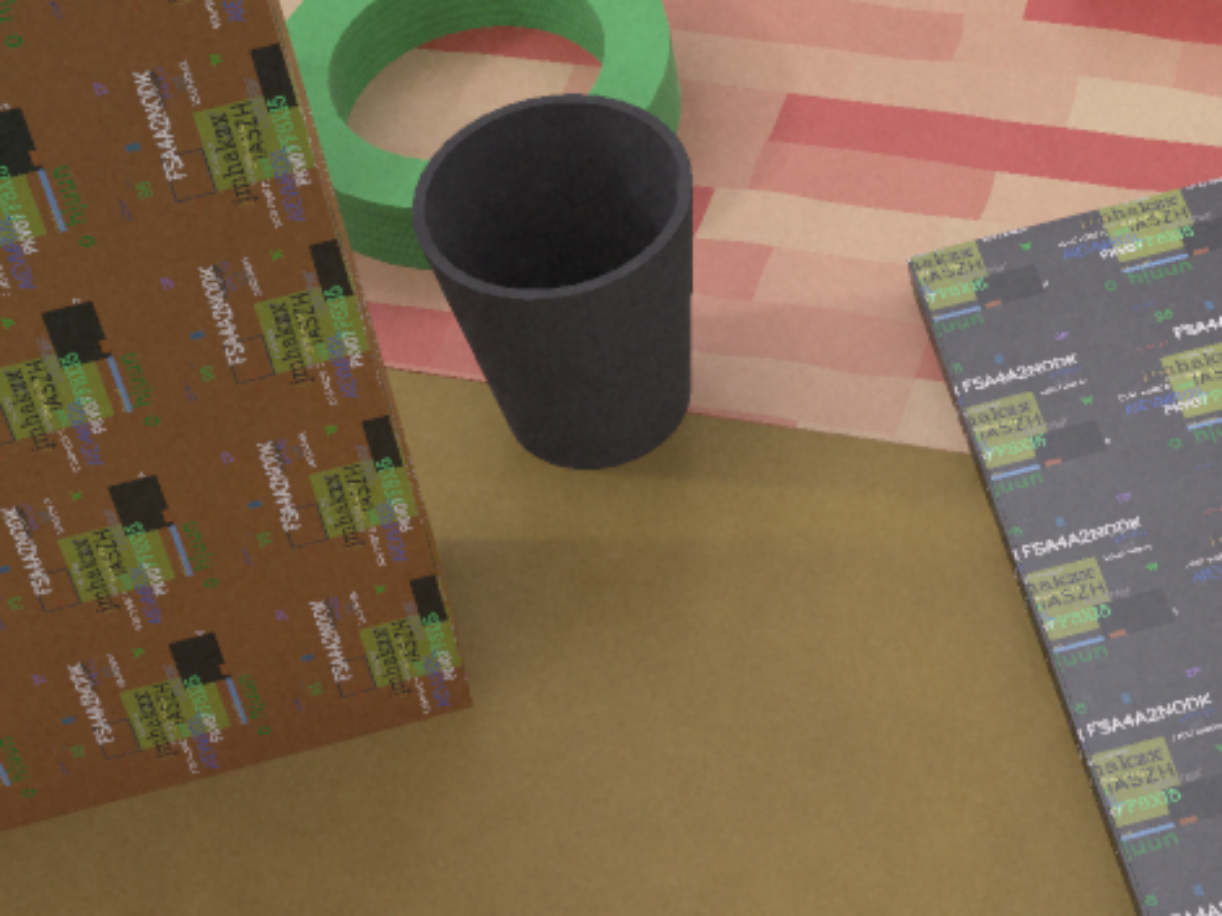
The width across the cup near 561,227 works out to 62 millimeters.
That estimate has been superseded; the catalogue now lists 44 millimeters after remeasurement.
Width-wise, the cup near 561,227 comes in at 44 millimeters.
